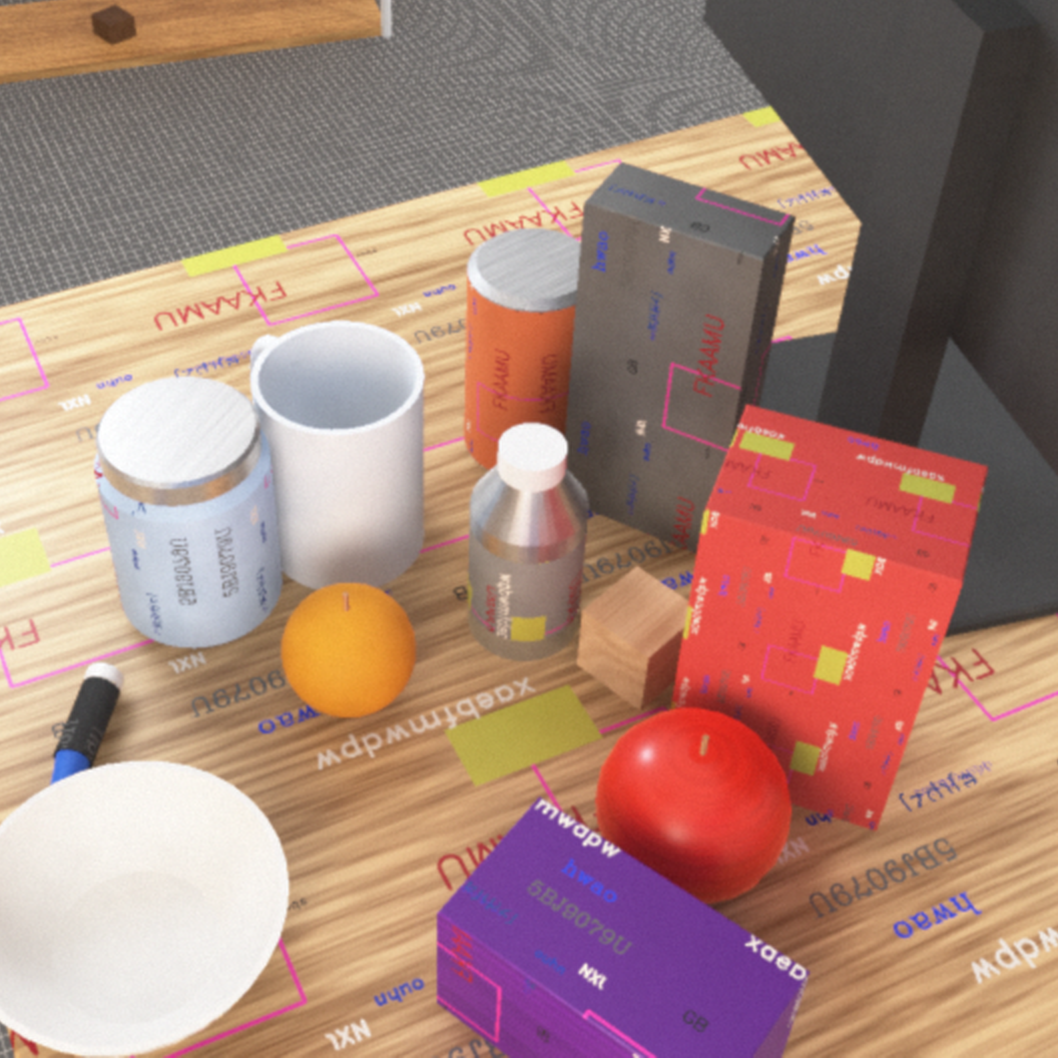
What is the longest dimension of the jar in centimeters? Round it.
13 centimetres
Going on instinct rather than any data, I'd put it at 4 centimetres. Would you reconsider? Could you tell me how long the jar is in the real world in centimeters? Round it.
13 centimetres
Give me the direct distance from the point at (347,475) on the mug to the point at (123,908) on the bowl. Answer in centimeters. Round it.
21 centimetres
